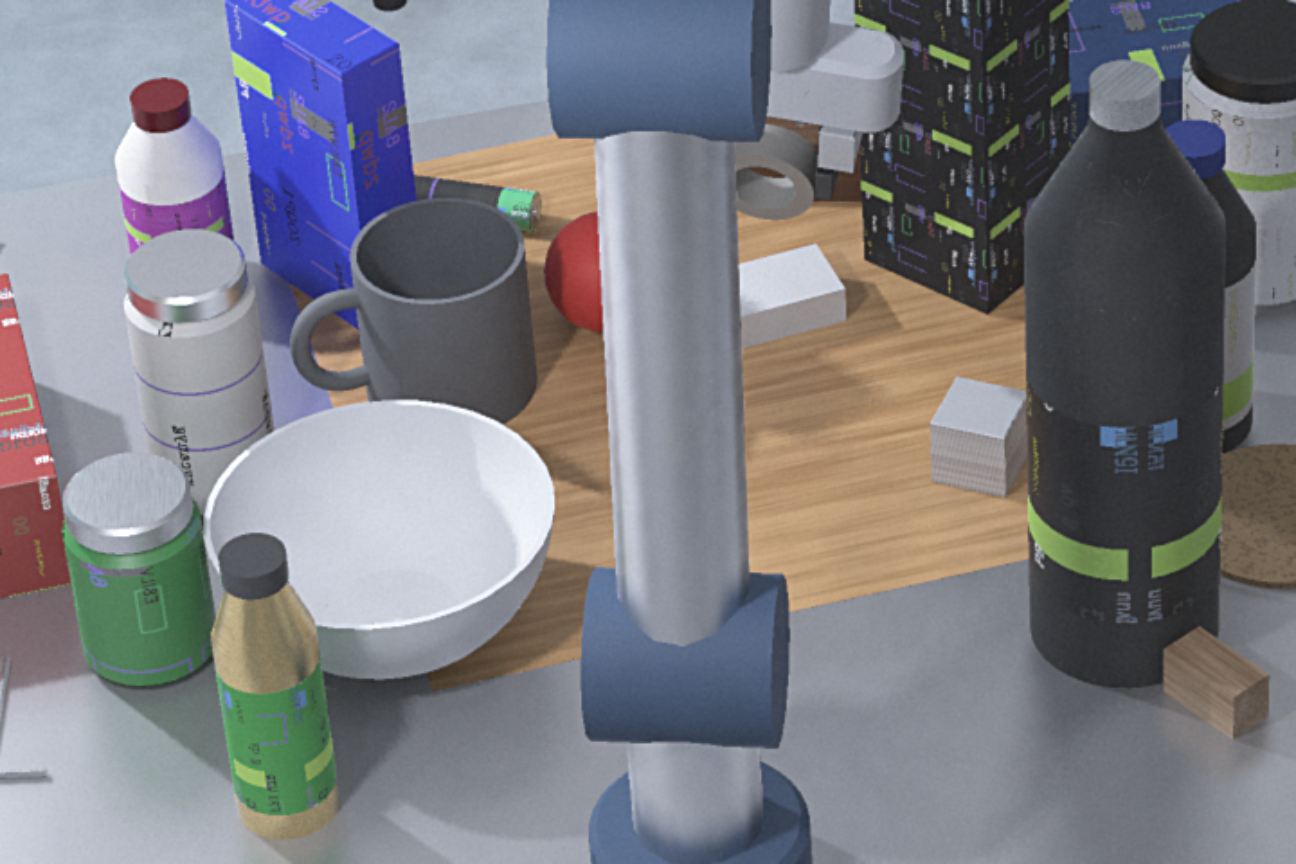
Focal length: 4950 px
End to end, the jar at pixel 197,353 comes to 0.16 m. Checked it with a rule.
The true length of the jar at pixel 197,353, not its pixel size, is 0.16 m.
